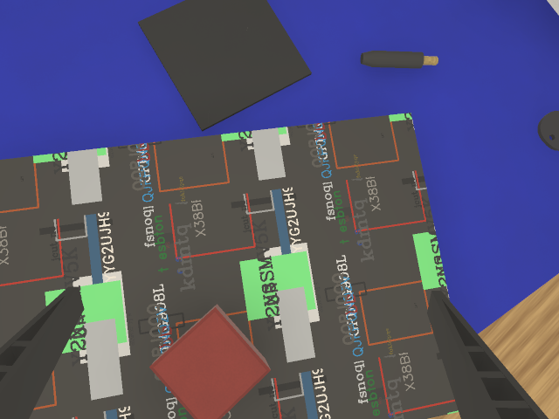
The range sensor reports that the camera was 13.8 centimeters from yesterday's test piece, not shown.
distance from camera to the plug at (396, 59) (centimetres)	28.8
